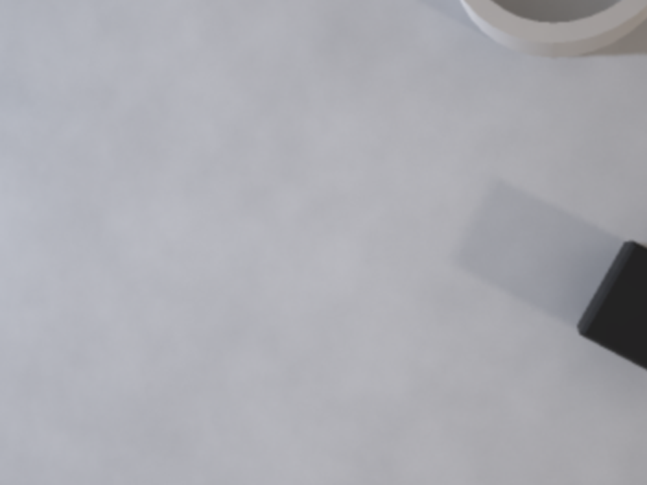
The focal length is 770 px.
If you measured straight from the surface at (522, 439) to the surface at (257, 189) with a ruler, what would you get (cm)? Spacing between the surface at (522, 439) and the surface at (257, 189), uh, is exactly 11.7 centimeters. 11.7 centimeters
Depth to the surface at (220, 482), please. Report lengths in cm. 26.2 centimeters
